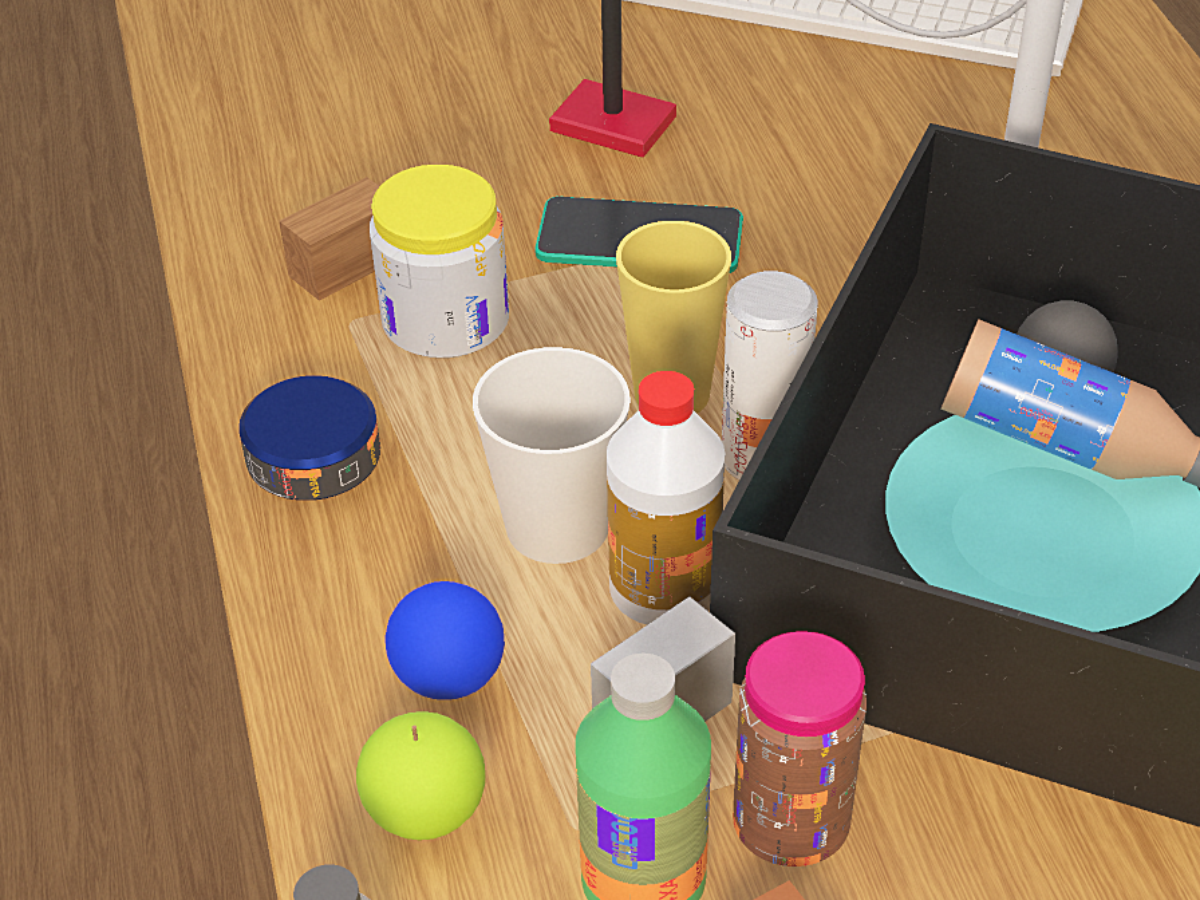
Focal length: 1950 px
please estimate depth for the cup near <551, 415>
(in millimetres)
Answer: About 1180 millimetres.
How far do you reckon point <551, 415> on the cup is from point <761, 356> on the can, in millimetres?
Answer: About 135 millimetres.
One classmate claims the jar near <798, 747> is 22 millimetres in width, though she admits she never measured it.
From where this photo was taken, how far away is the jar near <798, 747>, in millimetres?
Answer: About 954 millimetres.
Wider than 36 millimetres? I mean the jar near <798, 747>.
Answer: Yes.
